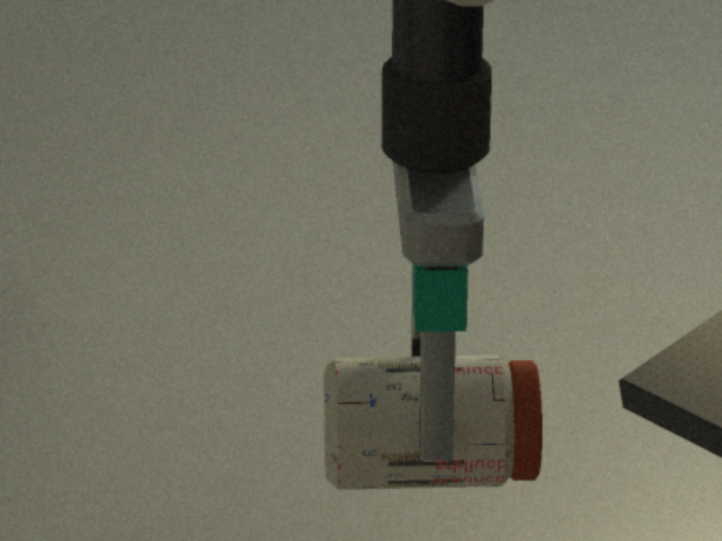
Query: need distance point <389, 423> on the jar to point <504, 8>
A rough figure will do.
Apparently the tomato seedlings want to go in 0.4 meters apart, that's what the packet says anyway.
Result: 2.8 meters.
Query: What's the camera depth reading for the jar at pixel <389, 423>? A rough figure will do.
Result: 1.3 meters.
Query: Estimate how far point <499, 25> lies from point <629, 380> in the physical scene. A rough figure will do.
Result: 2.1 meters.
